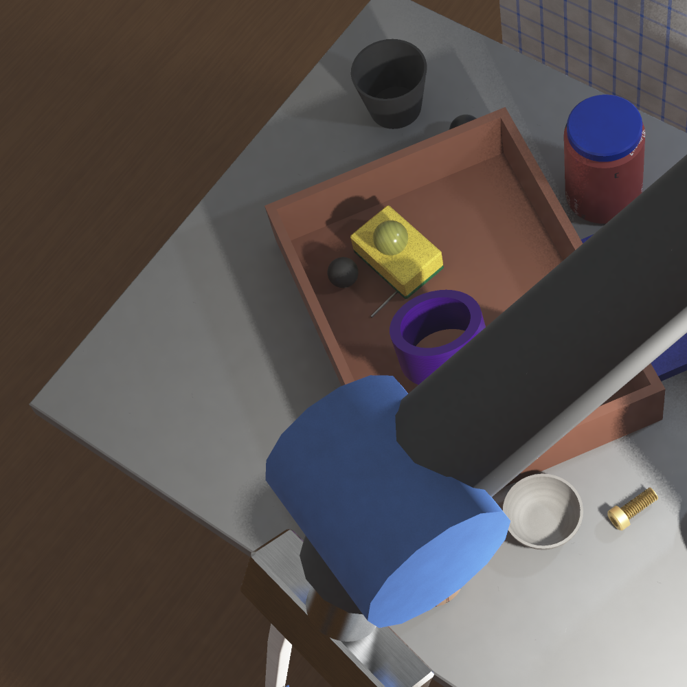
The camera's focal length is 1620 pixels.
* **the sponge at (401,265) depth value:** 72 inches
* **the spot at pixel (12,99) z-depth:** 115 inches
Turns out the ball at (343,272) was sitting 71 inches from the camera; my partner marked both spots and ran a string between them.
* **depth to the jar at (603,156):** 67 inches
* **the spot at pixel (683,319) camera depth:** 38 inches
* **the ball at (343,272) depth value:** 71 inches
